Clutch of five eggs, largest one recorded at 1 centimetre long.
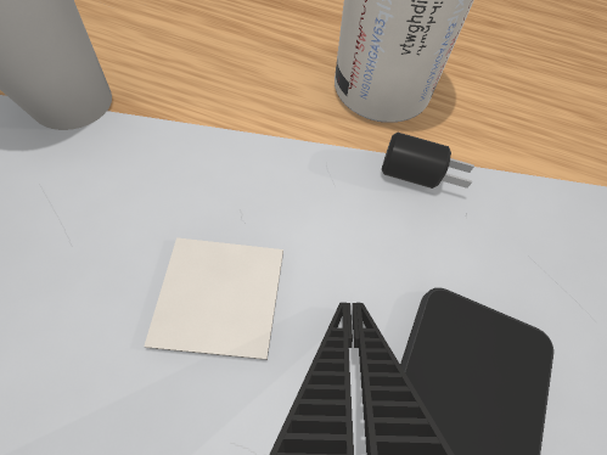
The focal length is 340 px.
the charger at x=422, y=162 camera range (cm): 20
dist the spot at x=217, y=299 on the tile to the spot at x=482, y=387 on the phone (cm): 14
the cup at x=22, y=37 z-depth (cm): 18
